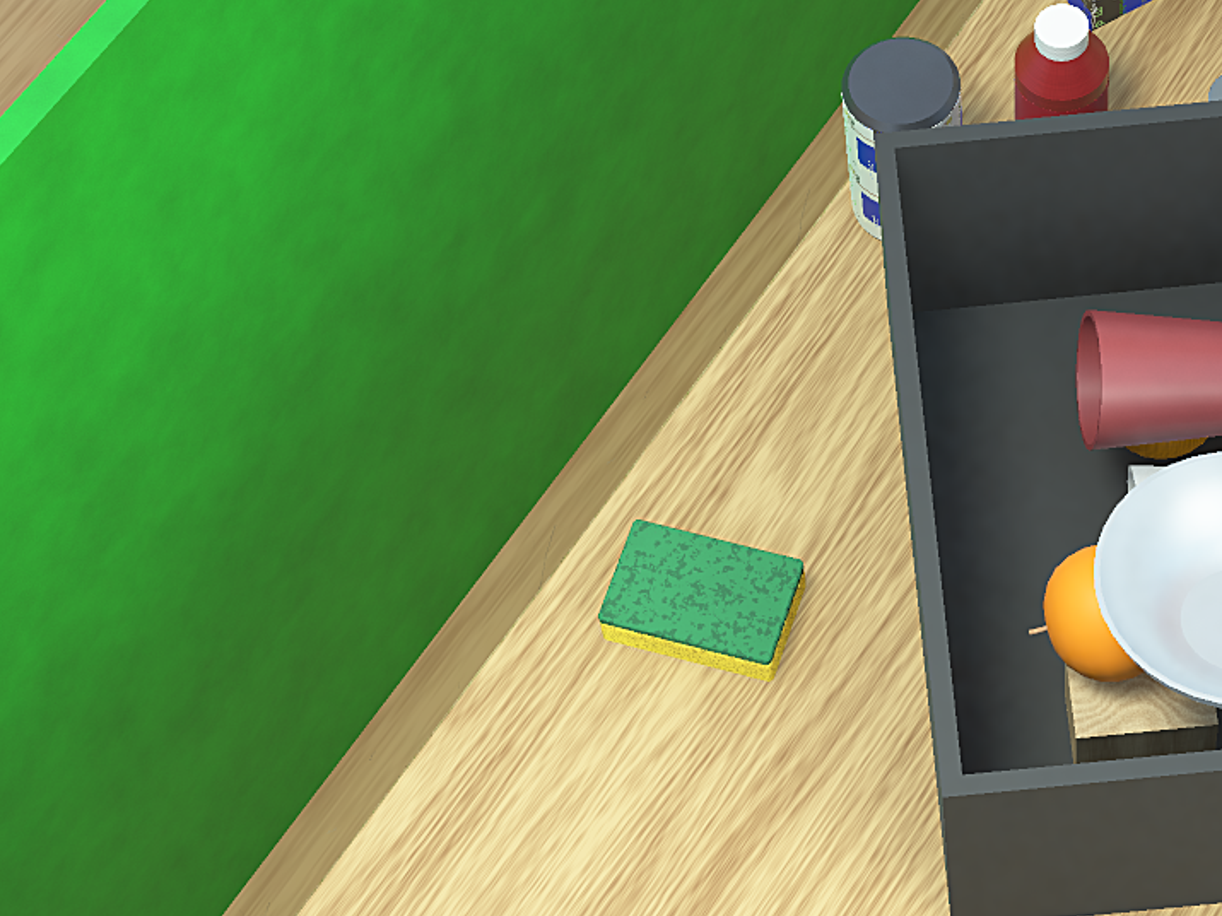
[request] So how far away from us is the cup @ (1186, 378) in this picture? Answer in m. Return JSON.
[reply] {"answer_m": 1.73}
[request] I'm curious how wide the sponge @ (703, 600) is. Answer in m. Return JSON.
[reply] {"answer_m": 0.07}
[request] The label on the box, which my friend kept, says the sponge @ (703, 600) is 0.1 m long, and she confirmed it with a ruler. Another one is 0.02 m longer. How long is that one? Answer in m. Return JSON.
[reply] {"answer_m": 0.12}
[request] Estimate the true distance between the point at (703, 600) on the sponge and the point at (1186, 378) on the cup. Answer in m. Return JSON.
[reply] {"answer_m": 0.28}
